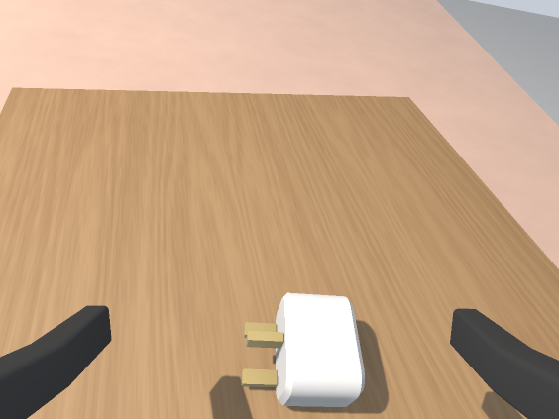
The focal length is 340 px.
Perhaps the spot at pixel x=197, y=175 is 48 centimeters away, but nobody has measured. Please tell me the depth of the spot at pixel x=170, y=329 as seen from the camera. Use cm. I'd estimate 16.6 centimeters.
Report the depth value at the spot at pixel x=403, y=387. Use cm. Its depth is about 16.6 centimeters.
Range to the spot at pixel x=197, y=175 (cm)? I'd say 24.1 centimeters.
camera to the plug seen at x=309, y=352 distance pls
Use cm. The plug seen at x=309, y=352 sits about 13.7 centimeters away.
